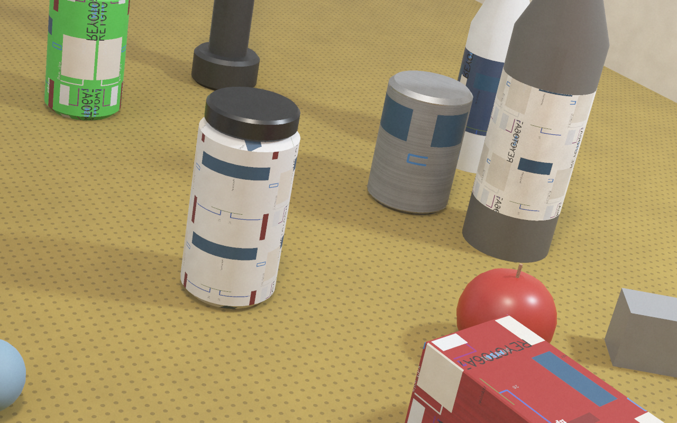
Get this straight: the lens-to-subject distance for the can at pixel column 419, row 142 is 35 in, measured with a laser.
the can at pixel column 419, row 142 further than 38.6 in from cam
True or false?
False.
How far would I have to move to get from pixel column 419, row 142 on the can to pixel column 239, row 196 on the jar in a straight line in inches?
9.6 in
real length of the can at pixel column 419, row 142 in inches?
4.9 in end to end.
